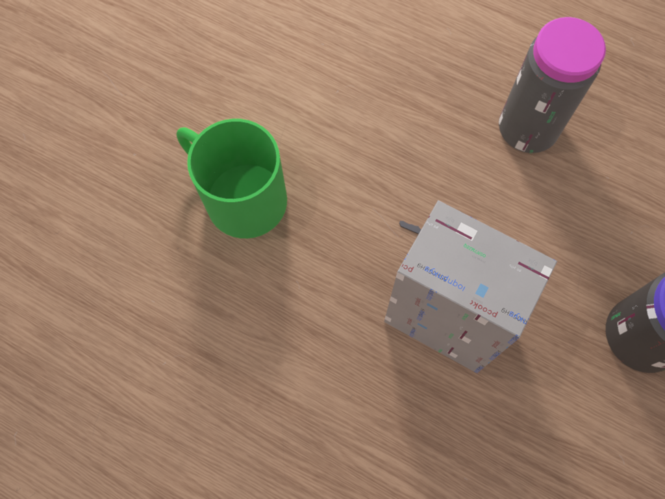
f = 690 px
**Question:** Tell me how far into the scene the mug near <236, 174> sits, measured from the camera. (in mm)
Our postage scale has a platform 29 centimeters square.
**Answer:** 725 millimeters

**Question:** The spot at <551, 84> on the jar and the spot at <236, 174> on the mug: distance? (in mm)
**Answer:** 324 millimeters

